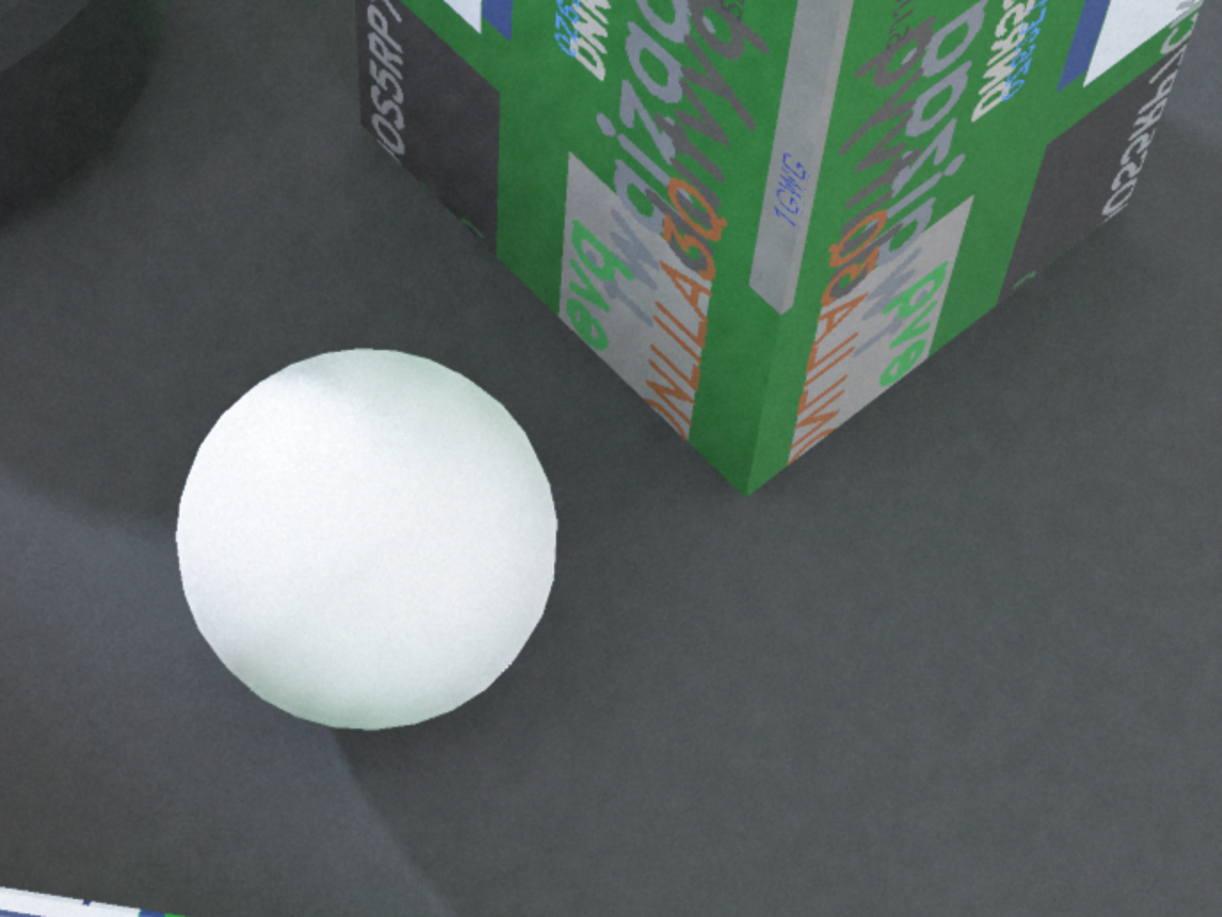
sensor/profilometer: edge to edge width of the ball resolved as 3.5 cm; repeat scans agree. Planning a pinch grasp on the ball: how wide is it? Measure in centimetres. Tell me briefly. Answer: In reality, the ball is 3.5 cm wide.
